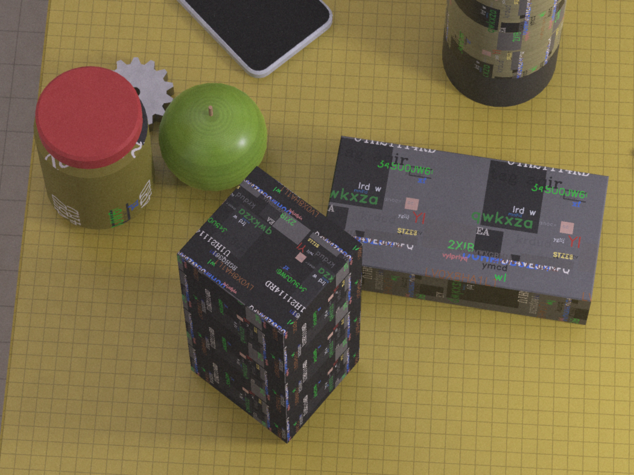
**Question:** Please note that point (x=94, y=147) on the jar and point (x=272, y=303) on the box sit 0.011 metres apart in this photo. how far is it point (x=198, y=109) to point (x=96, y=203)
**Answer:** They're about 0.09 metres apart.

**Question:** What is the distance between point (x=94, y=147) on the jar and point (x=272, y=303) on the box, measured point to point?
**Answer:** It looks closer to 0.19 metres, so I'd double-check that 0.011 metres.

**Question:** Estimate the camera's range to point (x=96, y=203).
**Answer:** Its depth is about 1.7 metres.

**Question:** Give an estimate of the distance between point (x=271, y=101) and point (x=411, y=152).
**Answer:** It's about 0.11 metres.

